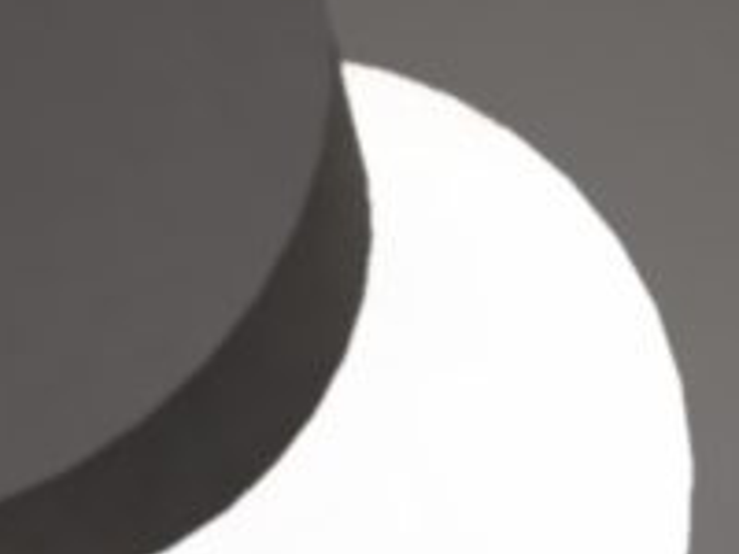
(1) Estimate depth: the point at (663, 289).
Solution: Looks like 22 cm.
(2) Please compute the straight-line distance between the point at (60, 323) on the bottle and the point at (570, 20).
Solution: The distance is about 20 cm.
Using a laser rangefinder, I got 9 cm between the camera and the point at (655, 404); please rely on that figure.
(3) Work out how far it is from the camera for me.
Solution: It's 9 cm.
